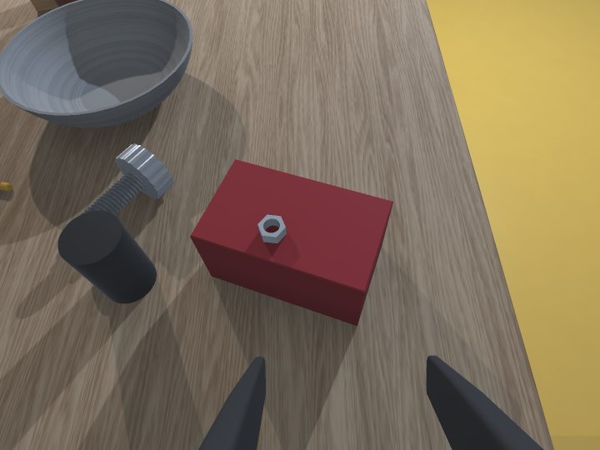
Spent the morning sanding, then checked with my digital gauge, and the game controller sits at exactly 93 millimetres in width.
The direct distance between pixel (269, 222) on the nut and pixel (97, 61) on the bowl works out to 342 millimetres.
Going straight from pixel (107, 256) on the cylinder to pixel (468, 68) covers 1533 millimetres.
